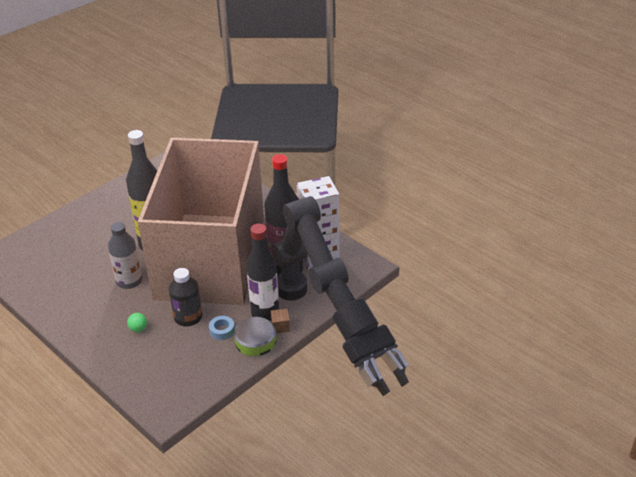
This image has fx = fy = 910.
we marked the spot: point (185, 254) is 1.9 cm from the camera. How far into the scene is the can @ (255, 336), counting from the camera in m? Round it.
1.8 m
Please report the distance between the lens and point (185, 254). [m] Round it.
About 1.9 m, going by the photo. Is 1.9 cm a typo?
